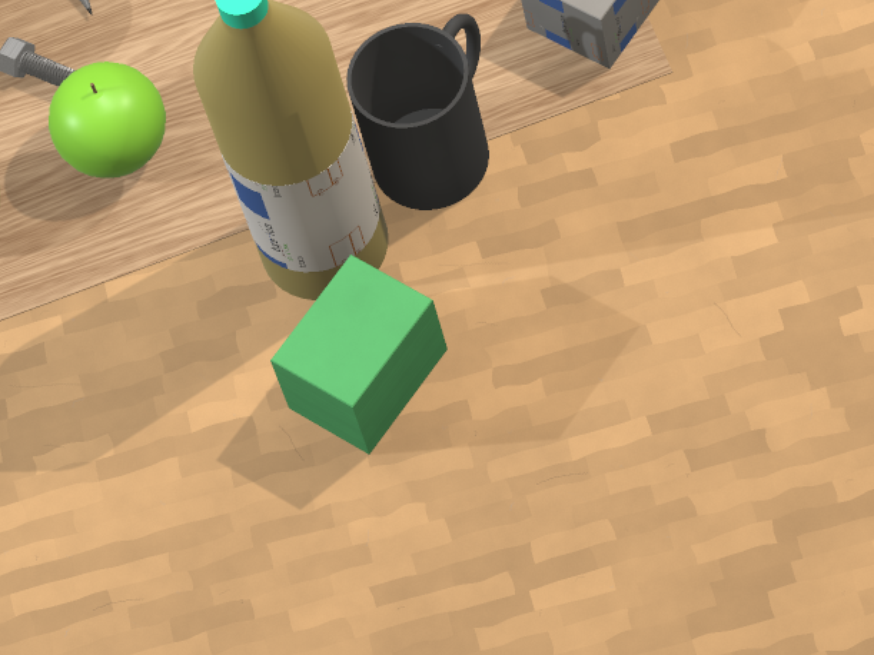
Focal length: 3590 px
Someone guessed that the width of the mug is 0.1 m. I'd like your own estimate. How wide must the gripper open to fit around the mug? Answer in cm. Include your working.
Depth ≈ 235.6 cm
Opposite edges: (360, 126), (478, 106)
Size in pixels = √((478 − 360)² + (126 − 106)²) = 120 px
Actual size = depth × size in pixels ÷ focal length = 235.6 × 120 ÷ 3590 = 7.9 cm
